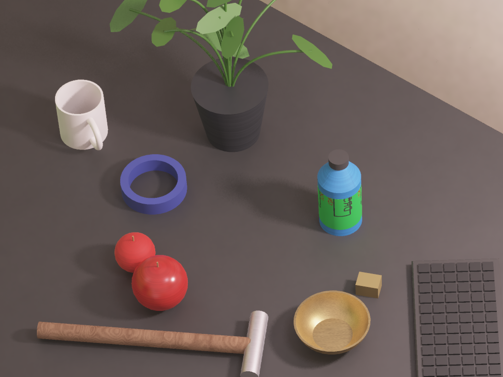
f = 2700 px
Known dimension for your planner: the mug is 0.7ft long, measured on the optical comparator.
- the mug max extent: 0.7ft
